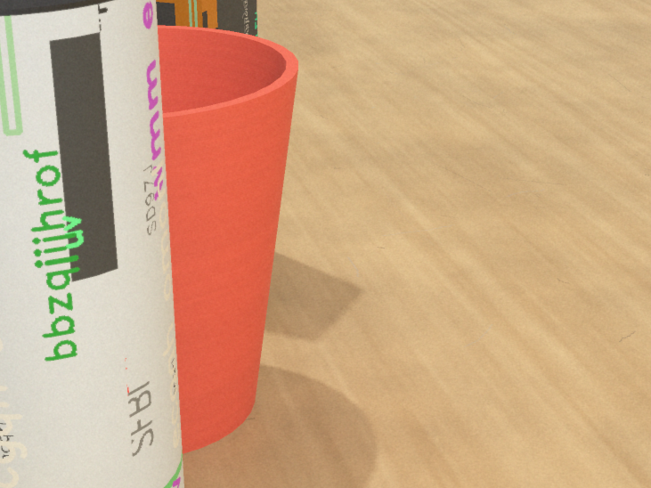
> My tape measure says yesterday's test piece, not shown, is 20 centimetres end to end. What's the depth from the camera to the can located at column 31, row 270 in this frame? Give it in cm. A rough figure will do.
22 centimetres
